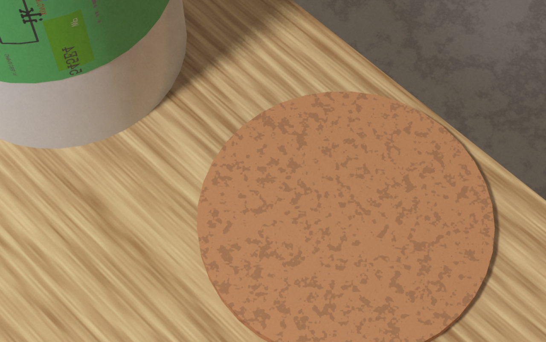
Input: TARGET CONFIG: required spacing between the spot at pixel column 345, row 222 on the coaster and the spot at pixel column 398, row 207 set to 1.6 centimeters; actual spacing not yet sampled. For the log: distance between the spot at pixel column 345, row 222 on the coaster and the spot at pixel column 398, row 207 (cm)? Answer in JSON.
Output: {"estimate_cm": 1.8}
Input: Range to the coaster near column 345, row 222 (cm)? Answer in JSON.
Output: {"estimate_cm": 33.2}
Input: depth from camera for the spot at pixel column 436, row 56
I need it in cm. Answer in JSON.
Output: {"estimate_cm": 149.8}
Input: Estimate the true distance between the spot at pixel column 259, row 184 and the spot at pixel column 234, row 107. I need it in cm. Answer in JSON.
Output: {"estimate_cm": 3.3}
